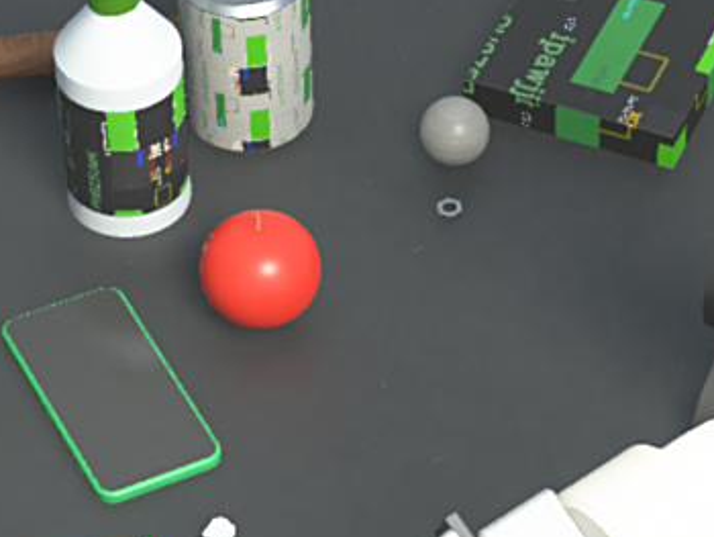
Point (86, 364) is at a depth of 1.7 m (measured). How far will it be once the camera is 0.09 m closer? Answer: That would be 1.61 m.
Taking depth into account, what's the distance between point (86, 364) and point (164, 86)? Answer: It comes to 0.13 m.
